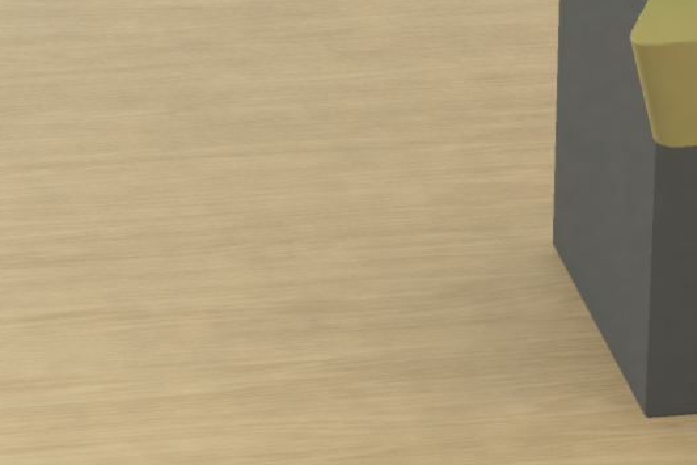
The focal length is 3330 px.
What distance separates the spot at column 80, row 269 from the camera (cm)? 327.8
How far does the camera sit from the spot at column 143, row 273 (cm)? 326.9
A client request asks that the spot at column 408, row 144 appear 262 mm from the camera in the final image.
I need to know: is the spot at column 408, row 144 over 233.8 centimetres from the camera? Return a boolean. True
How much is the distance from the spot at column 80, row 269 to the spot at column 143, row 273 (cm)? 6.2
